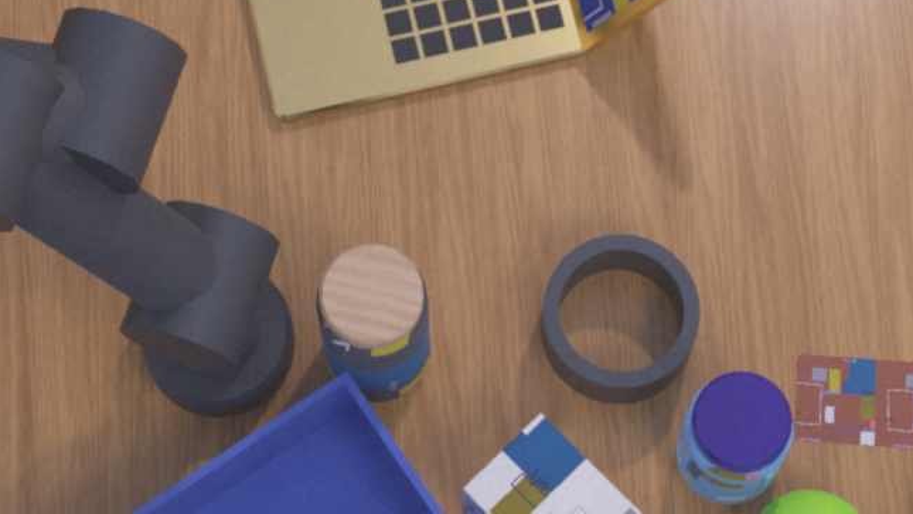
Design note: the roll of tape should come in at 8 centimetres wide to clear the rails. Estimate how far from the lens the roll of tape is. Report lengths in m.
roughly 1.73m

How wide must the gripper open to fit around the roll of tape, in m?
roughly 0.09m

